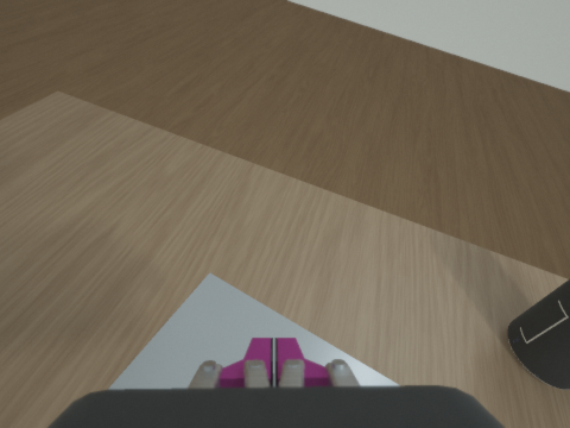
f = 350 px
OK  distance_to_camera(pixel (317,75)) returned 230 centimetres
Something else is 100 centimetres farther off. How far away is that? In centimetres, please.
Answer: 330 centimetres
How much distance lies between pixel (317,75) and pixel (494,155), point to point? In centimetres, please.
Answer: 116.8 centimetres
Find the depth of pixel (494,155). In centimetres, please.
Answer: 204.1 centimetres
